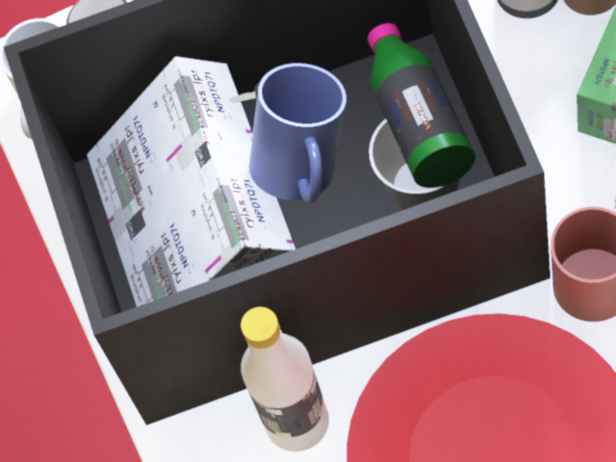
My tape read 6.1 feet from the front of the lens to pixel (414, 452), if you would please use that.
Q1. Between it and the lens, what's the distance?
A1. 6.1 feet

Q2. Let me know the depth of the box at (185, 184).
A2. 6.1 feet

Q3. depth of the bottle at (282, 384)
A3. 5.7 feet

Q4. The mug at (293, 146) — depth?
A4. 5.9 feet

